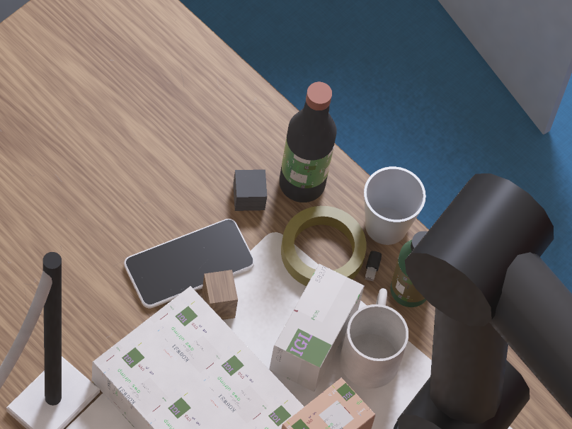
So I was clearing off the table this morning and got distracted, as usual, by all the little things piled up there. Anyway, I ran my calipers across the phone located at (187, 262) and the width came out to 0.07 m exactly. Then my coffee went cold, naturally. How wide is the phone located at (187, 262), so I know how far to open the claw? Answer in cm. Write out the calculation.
Physical size = 7.0 cm (from the question)
There's nothing to calculate: the width is 7.0 cm.
